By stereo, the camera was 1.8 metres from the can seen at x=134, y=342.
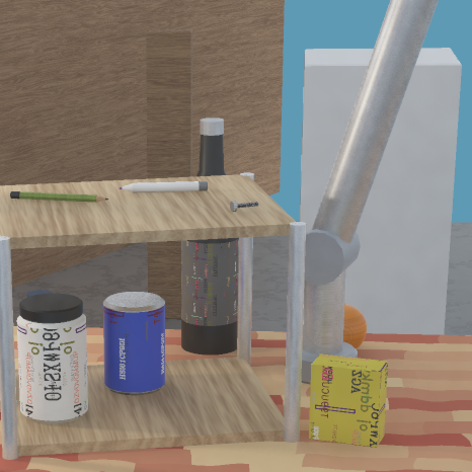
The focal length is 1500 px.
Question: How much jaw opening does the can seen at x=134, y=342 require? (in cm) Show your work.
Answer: Depth = 180.0 cm, as given
Edges: (103, 343), (164, 343)
Span in pixels = 164 - 103 = 61 px
Physical span = depth * span in pixels / focal length = 180.0 * 61 / 1500 = 7.3 cm
